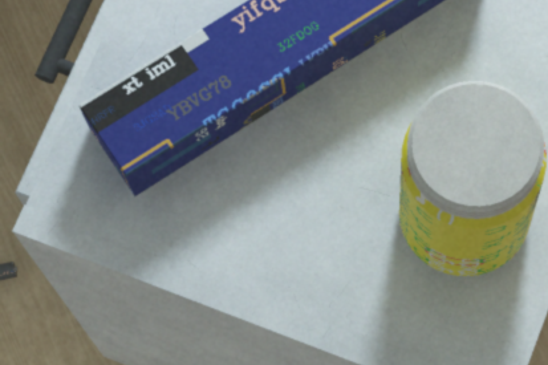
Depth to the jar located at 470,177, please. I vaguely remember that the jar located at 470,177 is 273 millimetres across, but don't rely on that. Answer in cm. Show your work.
Physical size ≈ 6.1 cm
Edges: (401, 178), (543, 178)
Apparent size = 543 − 401 = 142 px
Focal length ≈ 1920 px
Depth = focal length × physical size ÷ apparent size = 1920 × 6.1 ÷ 142 = 82.5 cm
